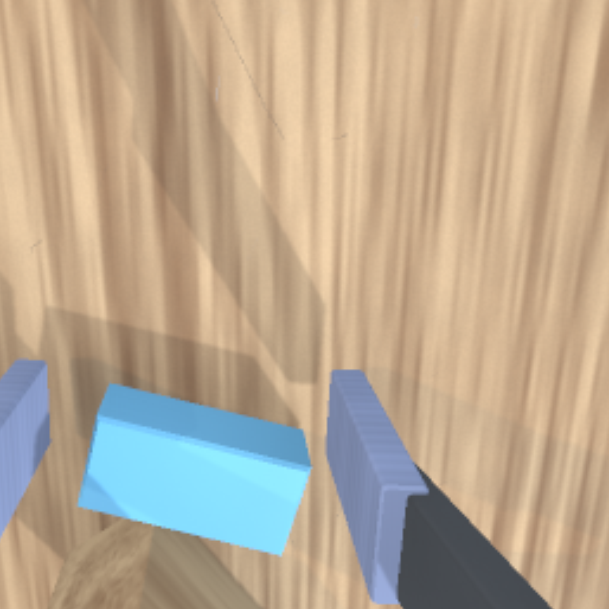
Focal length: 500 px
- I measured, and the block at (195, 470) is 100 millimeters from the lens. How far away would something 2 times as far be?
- 200 millimeters
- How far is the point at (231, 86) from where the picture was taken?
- 83 millimeters
